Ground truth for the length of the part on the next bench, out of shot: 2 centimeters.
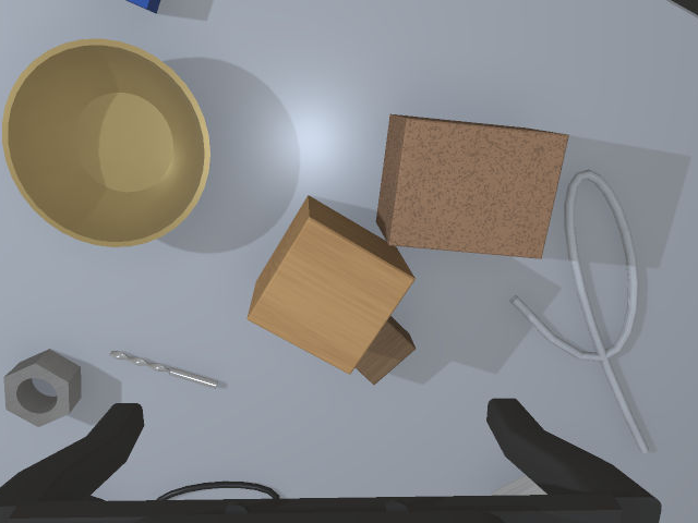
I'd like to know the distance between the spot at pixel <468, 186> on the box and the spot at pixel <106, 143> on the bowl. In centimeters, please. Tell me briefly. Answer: About 20 cm.
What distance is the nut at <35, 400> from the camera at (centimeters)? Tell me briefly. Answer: Maybe 34.7 cm.
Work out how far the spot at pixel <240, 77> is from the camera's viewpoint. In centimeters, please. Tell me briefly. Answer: The spot at pixel <240, 77> sits about 31 cm away.
